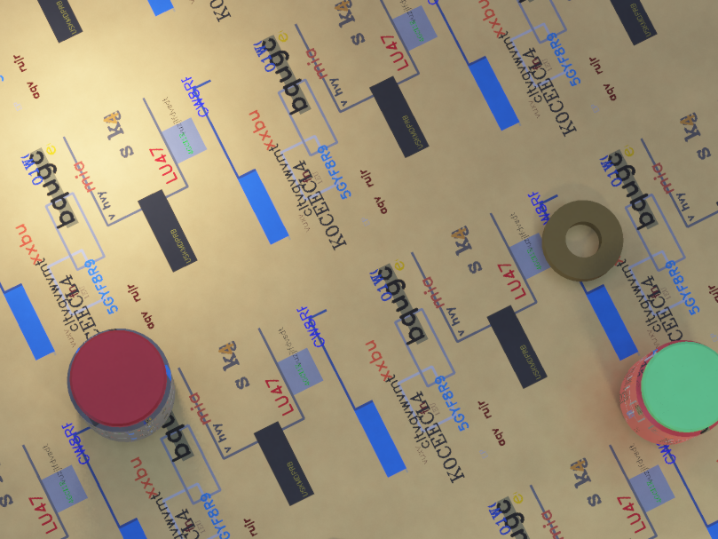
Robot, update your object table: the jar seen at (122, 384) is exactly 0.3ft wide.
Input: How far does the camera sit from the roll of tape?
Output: 8.3ft
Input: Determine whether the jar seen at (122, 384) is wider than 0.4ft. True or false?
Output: false
